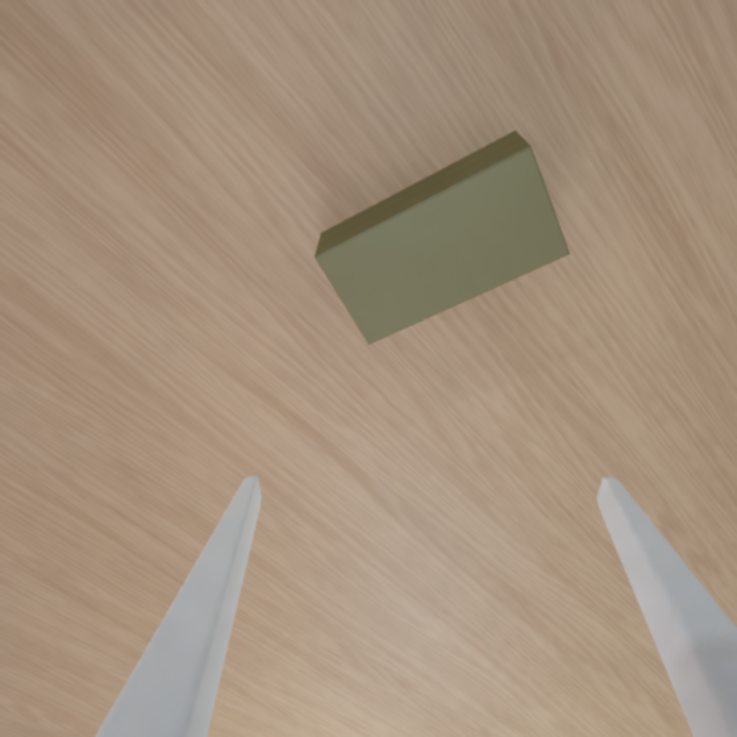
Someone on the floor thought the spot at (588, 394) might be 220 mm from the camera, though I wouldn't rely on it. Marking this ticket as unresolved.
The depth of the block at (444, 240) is 199 mm.
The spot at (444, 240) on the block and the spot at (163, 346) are 139 mm apart.
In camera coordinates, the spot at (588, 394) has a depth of 267 mm.
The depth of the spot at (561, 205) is 218 mm.
